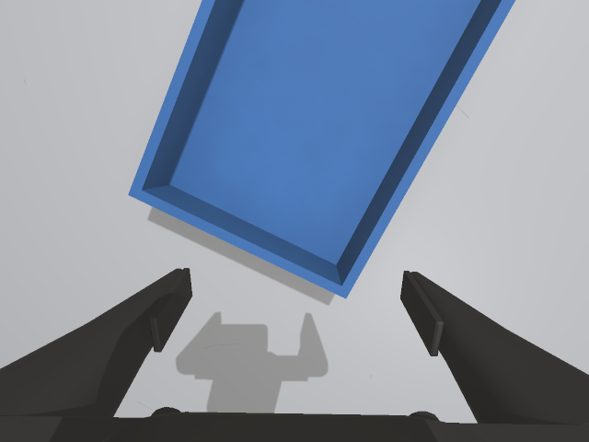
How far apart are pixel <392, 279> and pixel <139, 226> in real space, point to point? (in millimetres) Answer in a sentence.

The distance is about 227 millimeters.

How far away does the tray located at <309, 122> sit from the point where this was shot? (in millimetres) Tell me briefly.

Roughly 261 millimeters from the viewpoint.

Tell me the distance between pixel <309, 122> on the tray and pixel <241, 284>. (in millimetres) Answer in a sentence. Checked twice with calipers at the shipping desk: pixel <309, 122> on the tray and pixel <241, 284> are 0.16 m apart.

It comes to 160 millimeters.

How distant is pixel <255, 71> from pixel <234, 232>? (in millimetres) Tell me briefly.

Straight line: 133 millimeters.

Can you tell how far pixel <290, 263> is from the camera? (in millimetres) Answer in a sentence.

The depth is 250 millimeters.

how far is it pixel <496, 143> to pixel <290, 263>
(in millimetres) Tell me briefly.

Straight line: 201 millimeters.

